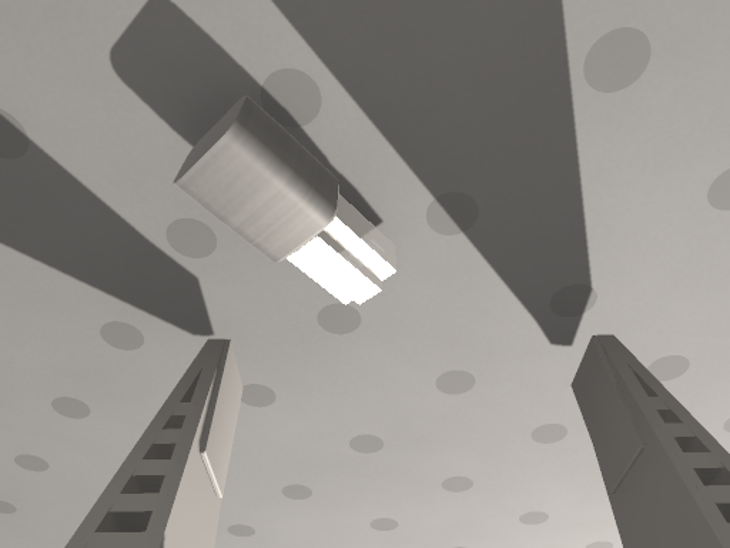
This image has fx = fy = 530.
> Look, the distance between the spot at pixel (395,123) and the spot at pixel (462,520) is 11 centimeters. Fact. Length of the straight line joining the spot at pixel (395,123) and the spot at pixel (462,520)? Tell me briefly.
Straight line: 11 centimeters.
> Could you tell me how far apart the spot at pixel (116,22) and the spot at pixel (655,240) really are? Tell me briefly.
7.6 centimeters
